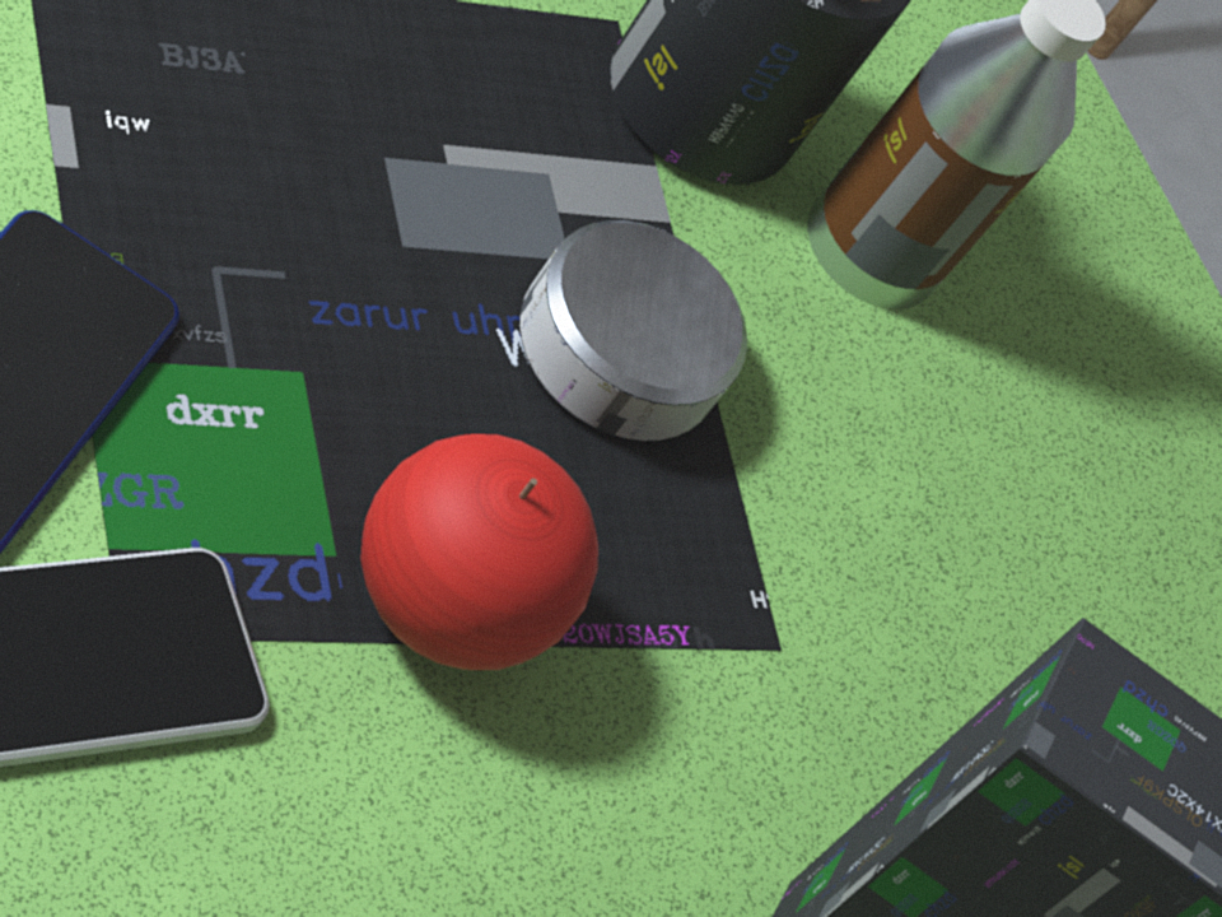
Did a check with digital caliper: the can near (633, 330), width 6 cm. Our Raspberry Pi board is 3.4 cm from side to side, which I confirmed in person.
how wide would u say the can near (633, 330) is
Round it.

6 cm

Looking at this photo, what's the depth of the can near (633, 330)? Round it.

The depth is 82 cm.

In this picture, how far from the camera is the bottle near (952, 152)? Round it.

It's 85 cm away.

